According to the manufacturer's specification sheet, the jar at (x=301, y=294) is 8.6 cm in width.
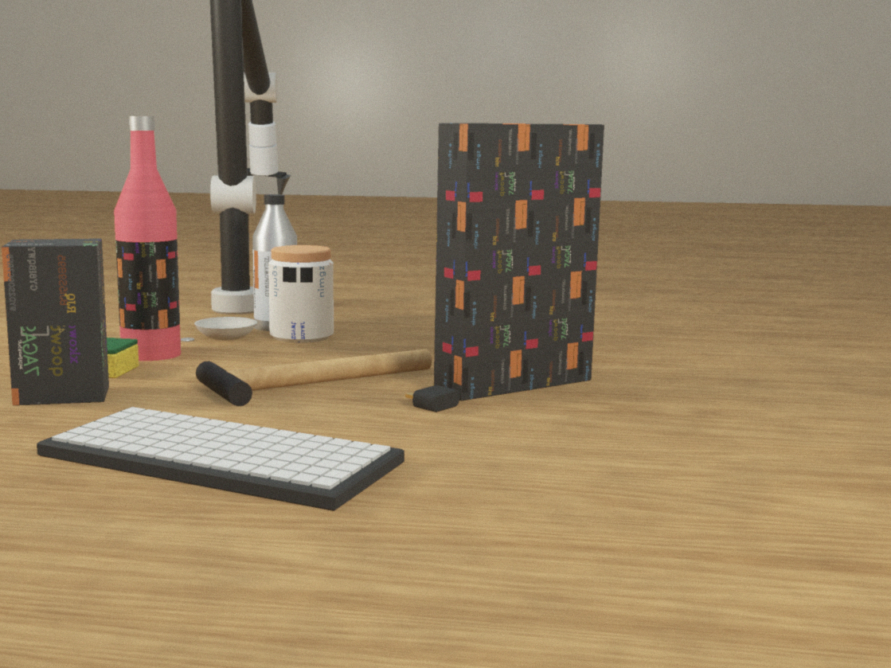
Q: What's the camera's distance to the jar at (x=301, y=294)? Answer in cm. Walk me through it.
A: Actual size ≈ 8.6 cm, as given
Edge pixels: (269, 293), (333, 293)
Size in the image = 333 − 269 = 64 px
Focal length ≈ 1020 px
Depth = focal length × actual size ÷ size in the image = 1020 × 8.6 ÷ 64 = 137.1 cm
